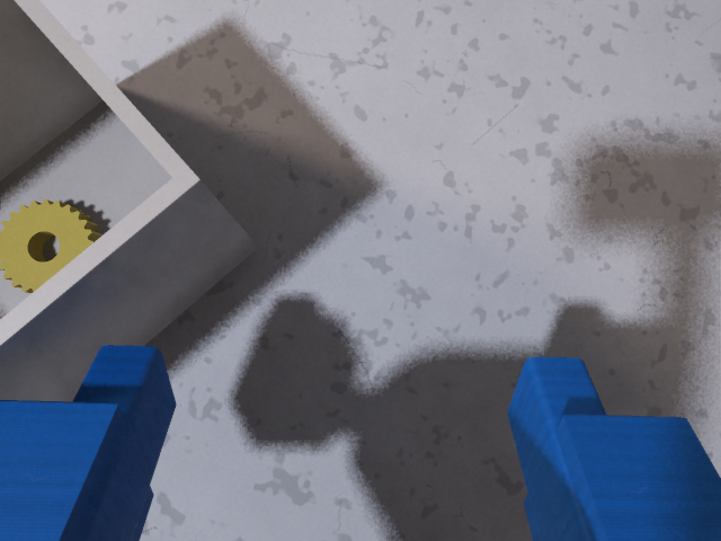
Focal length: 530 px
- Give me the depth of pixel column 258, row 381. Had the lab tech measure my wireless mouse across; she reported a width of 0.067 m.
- approx. 0.182 m
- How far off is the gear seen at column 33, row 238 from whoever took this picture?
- approx. 0.172 m
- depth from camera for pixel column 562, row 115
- approx. 0.199 m
